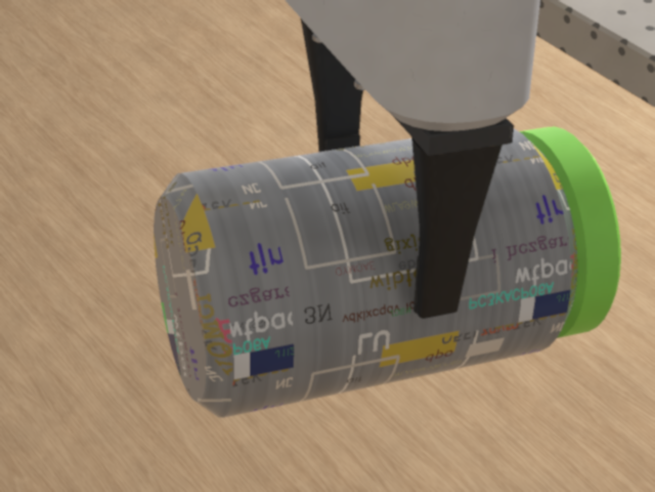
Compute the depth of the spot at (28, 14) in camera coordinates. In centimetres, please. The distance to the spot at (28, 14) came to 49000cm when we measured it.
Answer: Roughly 250cm. The 49000cm figure must have the wrong number or unit.
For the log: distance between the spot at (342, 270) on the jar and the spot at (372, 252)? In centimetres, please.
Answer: 1cm.
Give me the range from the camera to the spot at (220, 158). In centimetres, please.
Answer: 215cm.
